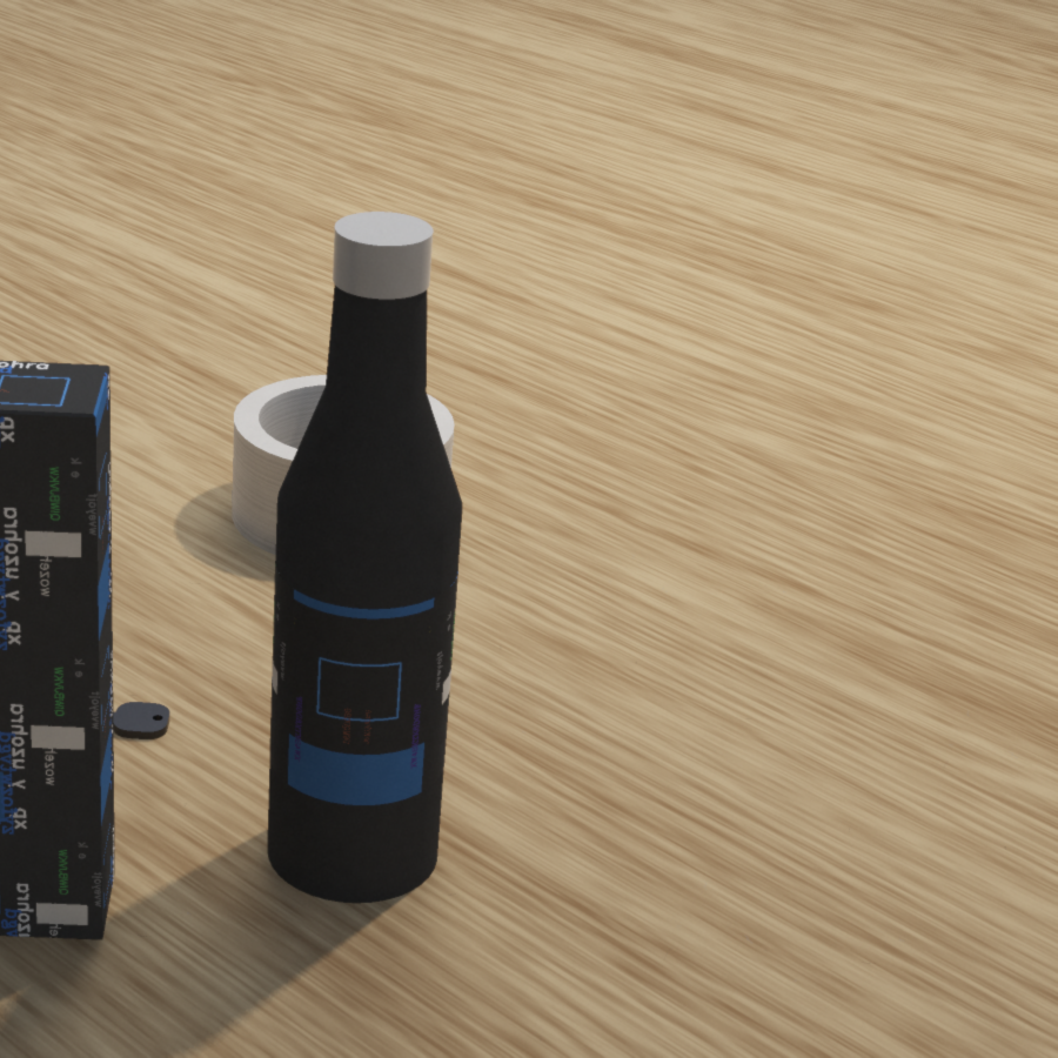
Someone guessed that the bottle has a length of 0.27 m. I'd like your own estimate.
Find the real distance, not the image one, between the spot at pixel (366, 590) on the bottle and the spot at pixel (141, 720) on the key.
Straight line: 0.177 m.
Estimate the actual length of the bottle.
Somewhere around 0.236 m.
